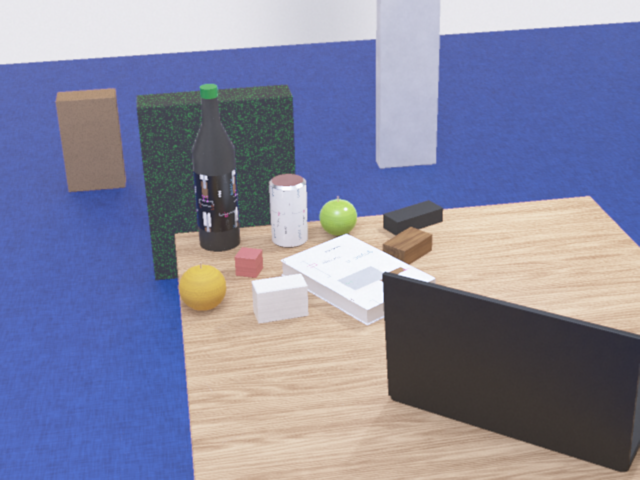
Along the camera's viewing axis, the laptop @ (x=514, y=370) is 130 centimeters out.
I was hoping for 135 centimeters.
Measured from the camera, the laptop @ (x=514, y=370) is 130 centimeters away.
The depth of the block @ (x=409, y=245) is 179 centimeters.
